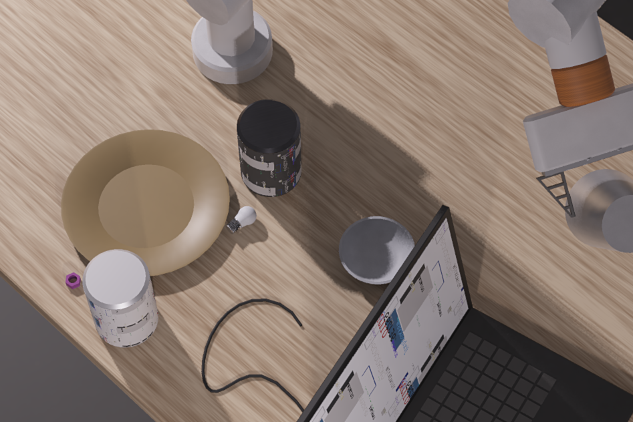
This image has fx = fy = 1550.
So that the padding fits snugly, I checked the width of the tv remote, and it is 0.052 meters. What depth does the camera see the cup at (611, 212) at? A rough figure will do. 1.6 meters
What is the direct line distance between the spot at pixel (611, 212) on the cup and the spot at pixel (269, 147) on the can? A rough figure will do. 0.4 meters
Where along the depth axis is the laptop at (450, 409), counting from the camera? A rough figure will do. 1.7 meters
